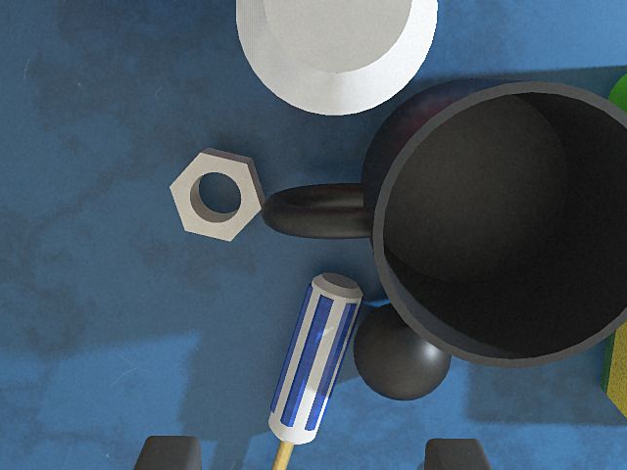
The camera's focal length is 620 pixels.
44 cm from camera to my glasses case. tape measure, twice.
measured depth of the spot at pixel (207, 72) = 25 cm
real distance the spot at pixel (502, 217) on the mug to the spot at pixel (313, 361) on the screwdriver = 10 cm
